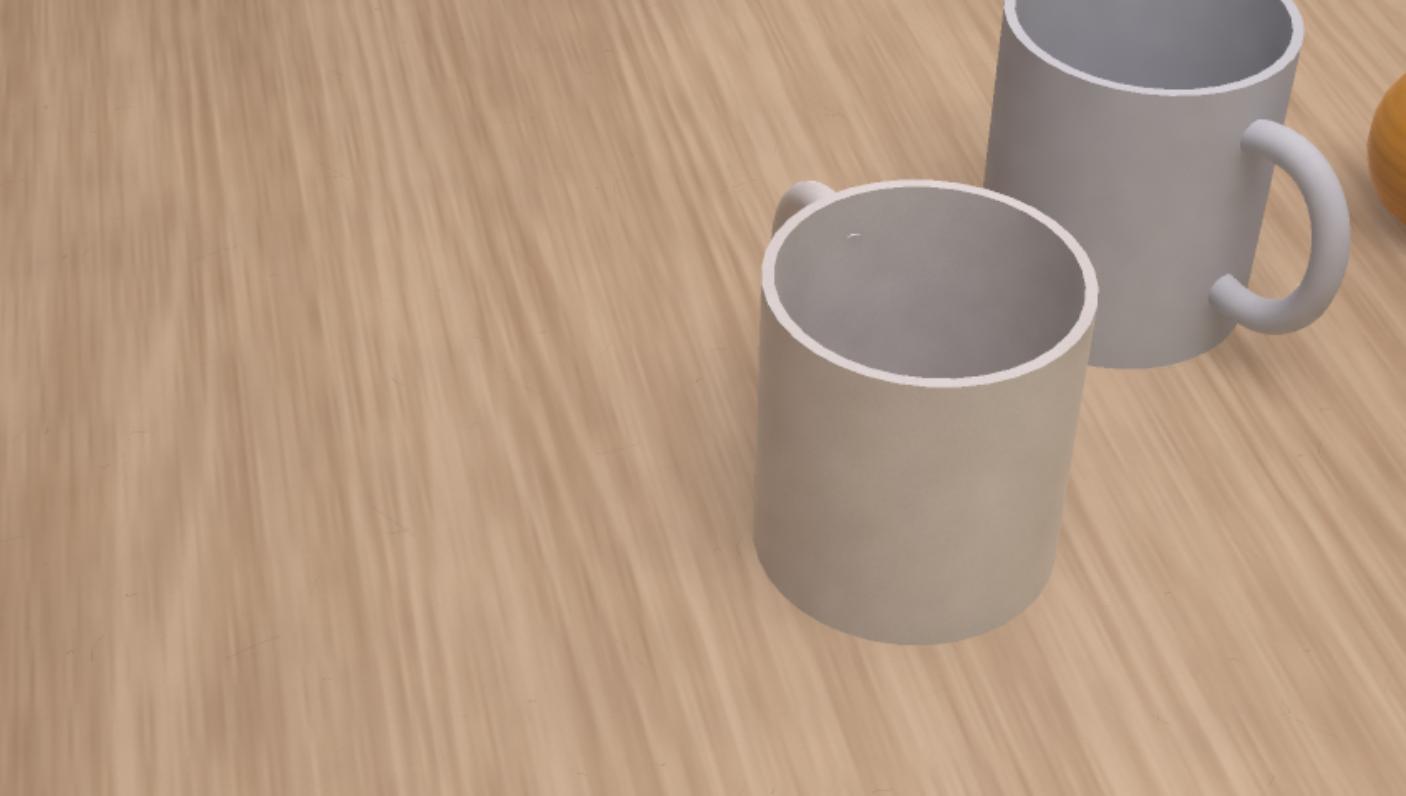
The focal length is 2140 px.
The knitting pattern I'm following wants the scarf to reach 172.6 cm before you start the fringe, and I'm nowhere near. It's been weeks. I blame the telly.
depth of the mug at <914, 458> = 49.9 cm
